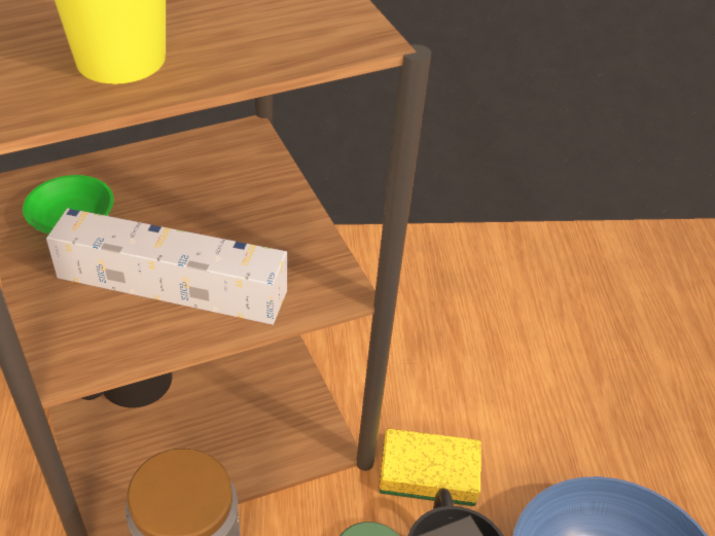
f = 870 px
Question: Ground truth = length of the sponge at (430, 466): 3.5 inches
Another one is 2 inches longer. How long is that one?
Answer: 5.5 inches.

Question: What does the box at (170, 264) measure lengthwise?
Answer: 7.3 inches.

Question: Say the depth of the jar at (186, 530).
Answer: 24.8 inches.

